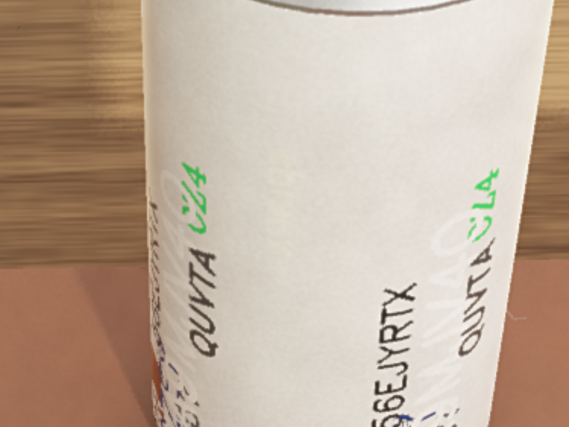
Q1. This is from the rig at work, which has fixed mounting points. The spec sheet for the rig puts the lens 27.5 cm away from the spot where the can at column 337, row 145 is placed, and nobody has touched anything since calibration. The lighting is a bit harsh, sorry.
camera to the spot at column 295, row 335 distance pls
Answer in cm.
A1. 30.2

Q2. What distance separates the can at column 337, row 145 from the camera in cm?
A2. 27.5

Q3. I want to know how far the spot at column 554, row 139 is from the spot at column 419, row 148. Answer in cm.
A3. 43.9

